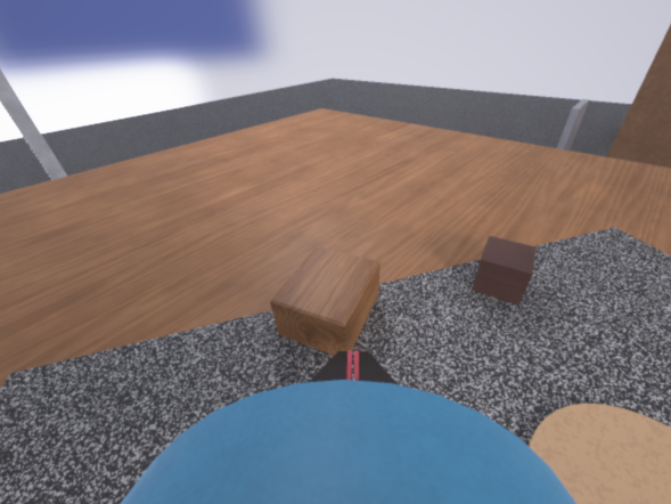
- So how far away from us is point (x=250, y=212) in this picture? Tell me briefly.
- Estimated at 0.317 m.
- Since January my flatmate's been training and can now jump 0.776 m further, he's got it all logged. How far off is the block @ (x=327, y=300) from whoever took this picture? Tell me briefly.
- The camera is 0.166 m from the block @ (x=327, y=300).
